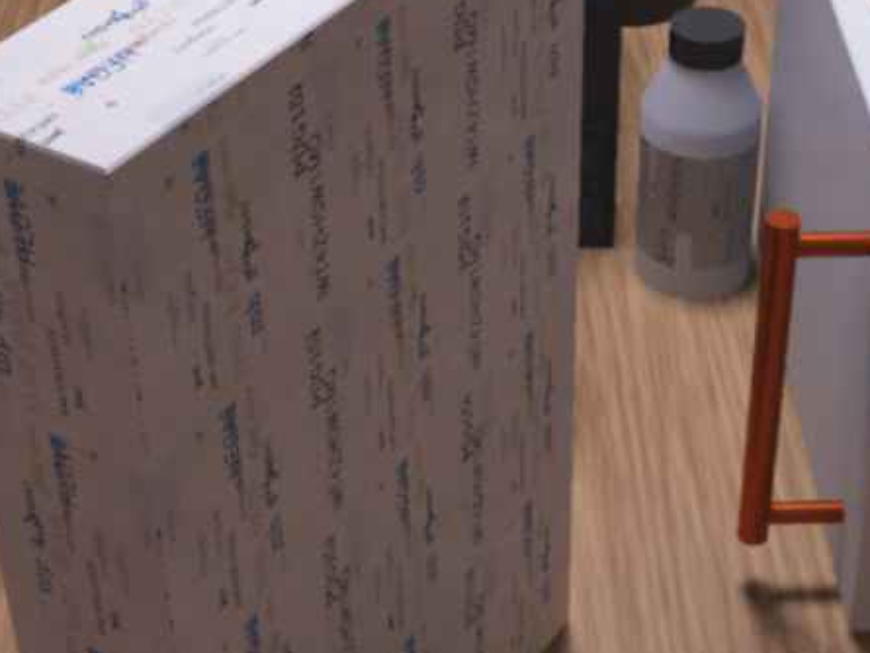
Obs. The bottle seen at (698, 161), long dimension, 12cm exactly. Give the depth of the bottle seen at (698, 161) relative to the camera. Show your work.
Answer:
Real size = 12.0 cm, as given
Edge pixels: (693, 298), (706, 7)
Size in the image = √((706 - 693)² + (298 - 7)²) = 291 px
Focal length ≈ 1970 px
Distance from the camera = focal length · real size / size in the image = 1970 · 12.0 / 291 = 81.2 cm
